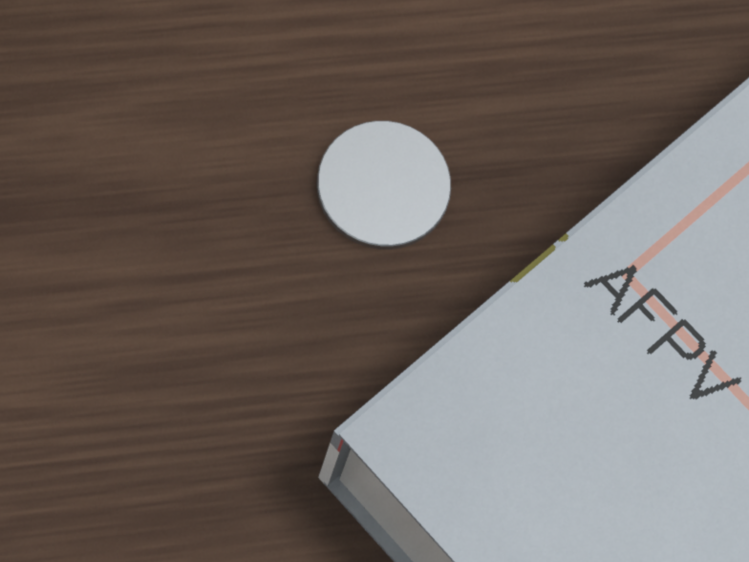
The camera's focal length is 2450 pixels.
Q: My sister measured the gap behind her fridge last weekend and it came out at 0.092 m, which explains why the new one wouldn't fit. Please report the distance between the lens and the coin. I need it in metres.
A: Around 0.392 m.
